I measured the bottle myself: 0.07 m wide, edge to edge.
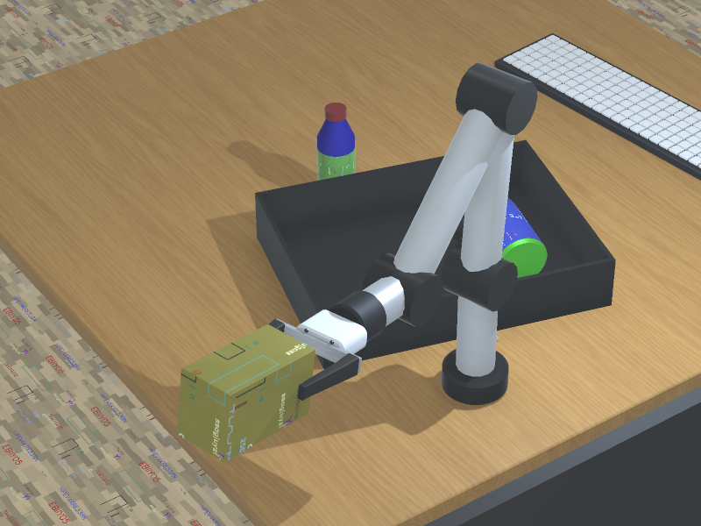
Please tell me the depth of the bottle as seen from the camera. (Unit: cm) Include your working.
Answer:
Actual size = 7.0 cm, as given
Edges: (317, 141), (354, 141)
Apparent size = 354 - 317 = 37 px
Focal length ≈ 1930 px
Distance = focal length · actual size / apparent size = 1930 · 7.0 / 37 = 365.1 cm
